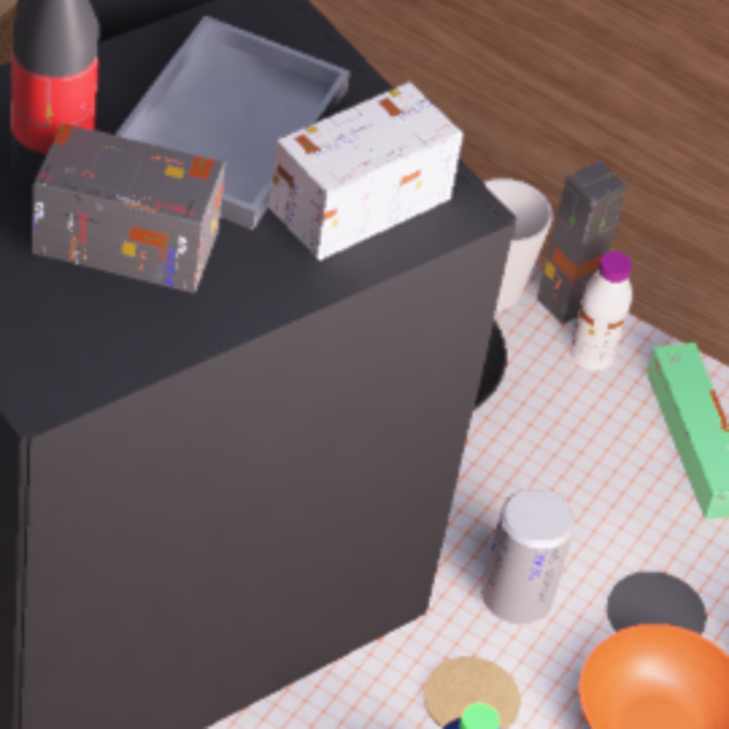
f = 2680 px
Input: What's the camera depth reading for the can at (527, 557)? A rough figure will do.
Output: Depth: 2.3 metres.
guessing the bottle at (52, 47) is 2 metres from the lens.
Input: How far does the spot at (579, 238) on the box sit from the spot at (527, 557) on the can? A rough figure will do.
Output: Looks like 0.4 metres.
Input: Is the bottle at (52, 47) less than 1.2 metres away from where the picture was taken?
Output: no
